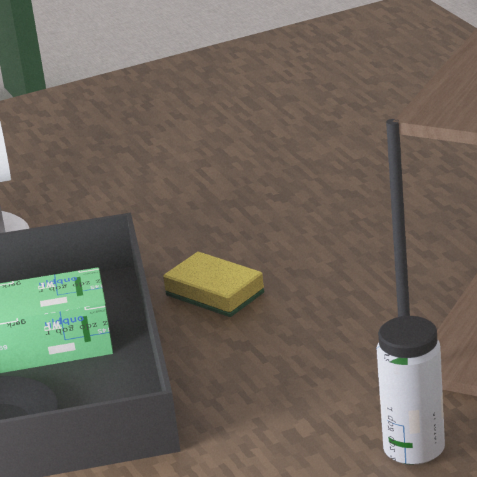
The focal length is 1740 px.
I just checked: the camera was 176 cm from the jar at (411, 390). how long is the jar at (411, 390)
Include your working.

Depth ≈ 176.0 cm (as stated)
Edges: (407, 315), (414, 464)
Size in pixels = √((414 - 407)² + (464 - 315)²) = 149 px
Actual size = depth × size in pixels / focal length = 176.0 × 149 / 1740 = 15.1 cm
